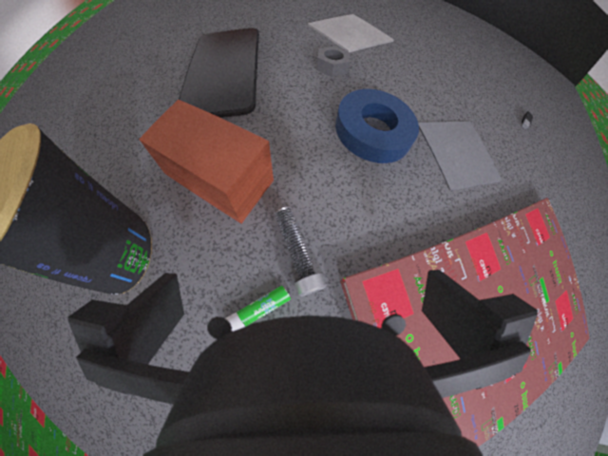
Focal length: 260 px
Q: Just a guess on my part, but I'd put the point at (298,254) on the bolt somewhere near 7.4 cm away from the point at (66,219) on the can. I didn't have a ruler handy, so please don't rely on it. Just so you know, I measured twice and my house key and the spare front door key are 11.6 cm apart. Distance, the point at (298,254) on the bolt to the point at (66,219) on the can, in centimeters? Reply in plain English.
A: About 13.2 cm apart.
